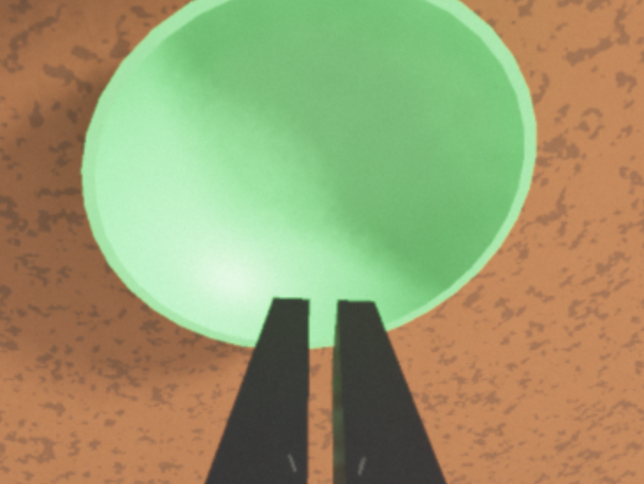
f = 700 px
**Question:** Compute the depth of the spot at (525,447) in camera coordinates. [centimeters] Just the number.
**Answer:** 33.5

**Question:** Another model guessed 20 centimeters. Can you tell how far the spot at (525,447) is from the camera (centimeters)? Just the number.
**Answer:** 33.5

